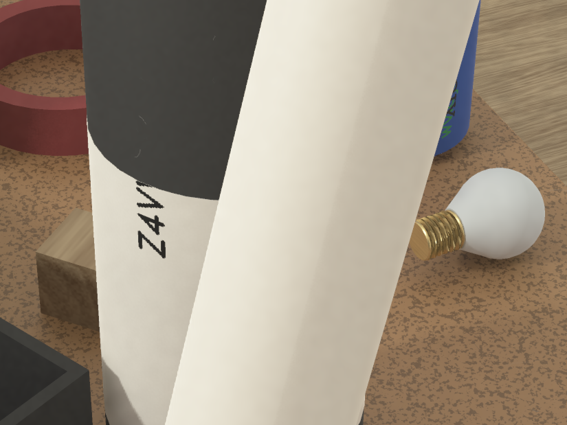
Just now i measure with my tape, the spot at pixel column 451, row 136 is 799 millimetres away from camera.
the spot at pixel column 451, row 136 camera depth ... 799 millimetres.
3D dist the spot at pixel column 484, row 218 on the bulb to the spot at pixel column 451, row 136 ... 79 millimetres.
